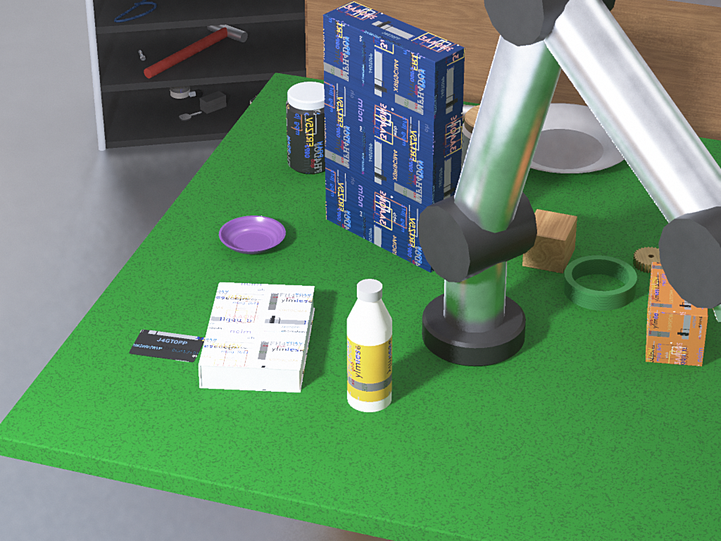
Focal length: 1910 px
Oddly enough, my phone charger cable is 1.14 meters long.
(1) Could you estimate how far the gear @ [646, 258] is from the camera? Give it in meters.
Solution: 2.56 meters
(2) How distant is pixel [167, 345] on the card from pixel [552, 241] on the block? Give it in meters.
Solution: 0.53 meters
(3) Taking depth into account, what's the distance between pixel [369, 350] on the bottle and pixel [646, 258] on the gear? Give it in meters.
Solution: 0.5 meters
